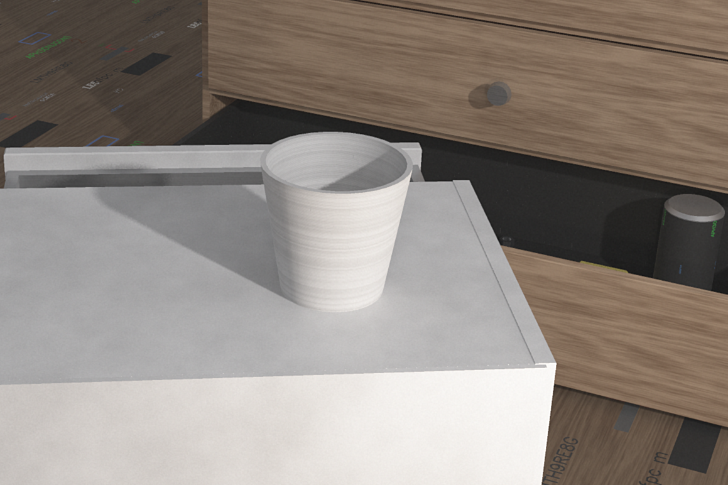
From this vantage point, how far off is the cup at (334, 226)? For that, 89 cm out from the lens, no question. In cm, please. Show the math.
Distance from the camera ≈ 89.0 cm (your figure)
No estimate is needed, so the answer is 89.0 cm.
